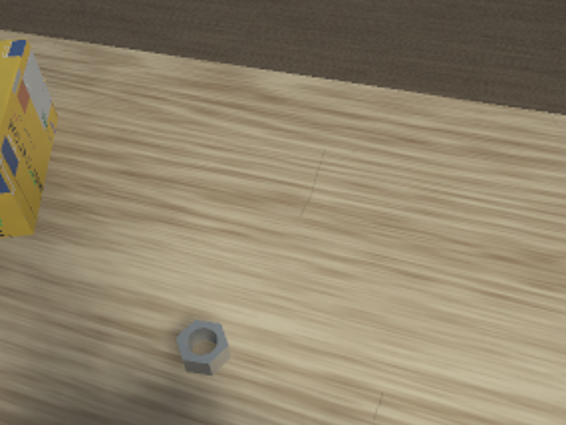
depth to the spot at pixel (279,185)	251mm
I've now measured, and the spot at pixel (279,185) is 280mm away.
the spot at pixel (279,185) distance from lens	280mm
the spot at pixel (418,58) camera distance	1655mm
